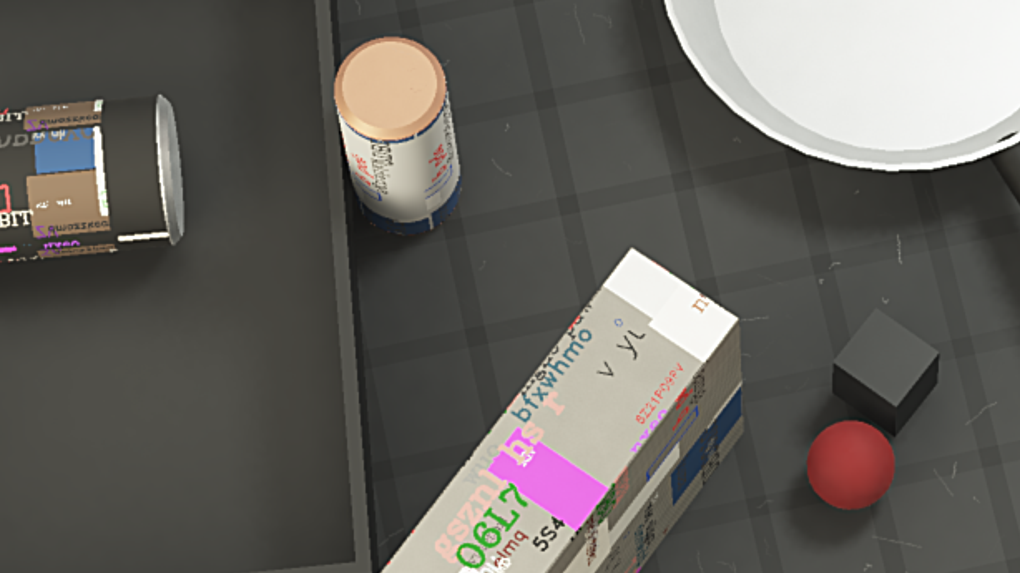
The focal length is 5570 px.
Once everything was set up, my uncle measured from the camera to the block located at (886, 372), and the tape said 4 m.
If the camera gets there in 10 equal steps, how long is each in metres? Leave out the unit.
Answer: 0.4
